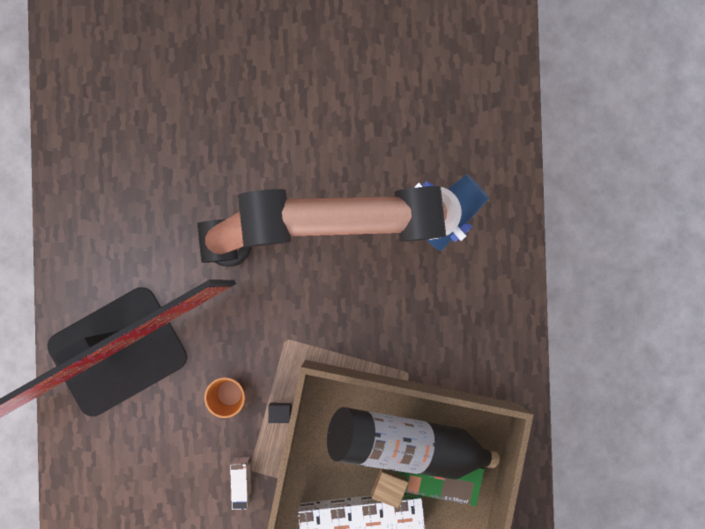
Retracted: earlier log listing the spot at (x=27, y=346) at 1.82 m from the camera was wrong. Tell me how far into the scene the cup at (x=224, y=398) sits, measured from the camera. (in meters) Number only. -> 1.93
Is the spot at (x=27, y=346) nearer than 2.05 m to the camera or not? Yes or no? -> No
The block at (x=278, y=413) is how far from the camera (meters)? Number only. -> 1.89
